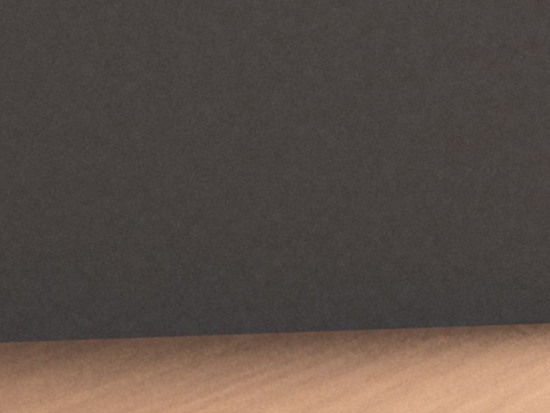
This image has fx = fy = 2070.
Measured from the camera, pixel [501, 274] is 58.2 cm away.
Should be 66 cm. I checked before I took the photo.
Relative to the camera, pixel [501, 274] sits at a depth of 66 cm.
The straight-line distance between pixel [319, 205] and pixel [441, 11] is 7.1 cm.
